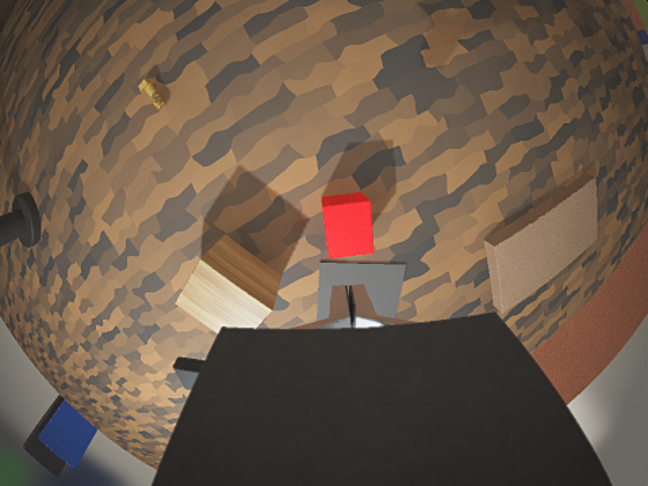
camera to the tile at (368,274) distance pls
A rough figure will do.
25 centimetres
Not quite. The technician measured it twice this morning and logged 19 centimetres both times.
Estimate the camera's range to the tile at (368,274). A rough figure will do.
19 centimetres
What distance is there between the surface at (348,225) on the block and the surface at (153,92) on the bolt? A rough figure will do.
17 centimetres
